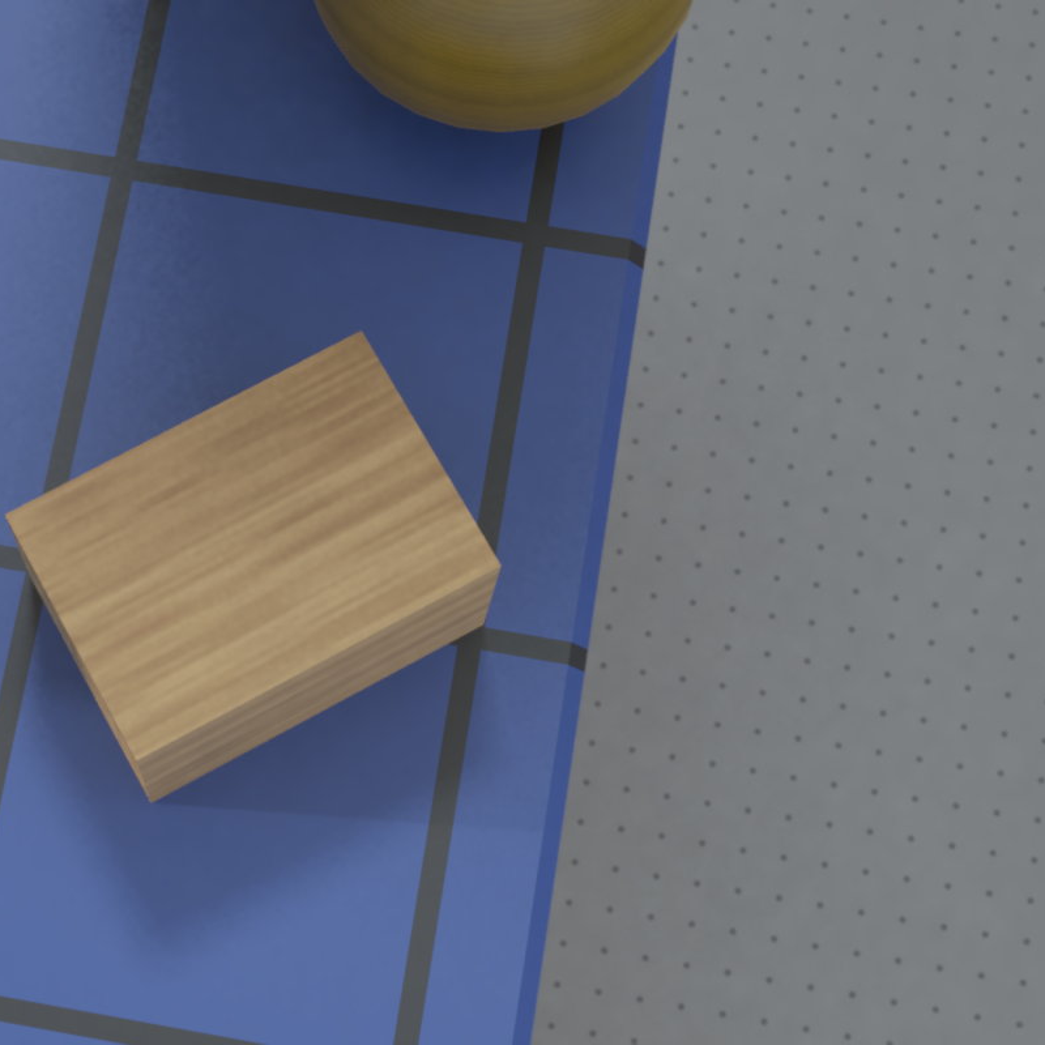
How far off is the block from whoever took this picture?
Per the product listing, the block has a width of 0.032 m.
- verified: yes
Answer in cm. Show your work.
Real size = 3.2 cm (your figure)
Edges: (75, 660), (440, 465)
Size in the image = sqrt((440 - 75)^2 + (660 - 465)^2) = 414 px
Focal length ≈ 2410 px
Distance = focal length * real size / size in the image = 2410 * 3.2 / 414 = 18.6 cm
